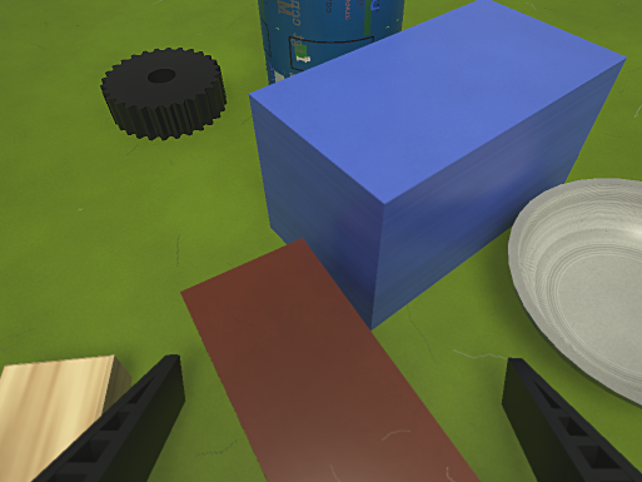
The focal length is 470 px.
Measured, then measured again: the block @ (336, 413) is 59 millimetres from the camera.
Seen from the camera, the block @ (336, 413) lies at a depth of 59 millimetres.
